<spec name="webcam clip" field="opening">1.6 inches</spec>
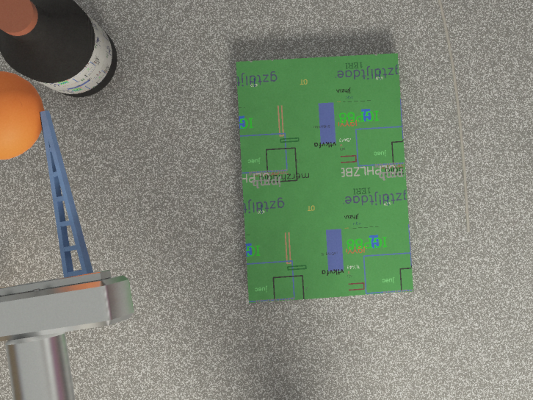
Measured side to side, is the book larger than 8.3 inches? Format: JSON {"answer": false}
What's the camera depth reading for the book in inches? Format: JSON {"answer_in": 44.7}
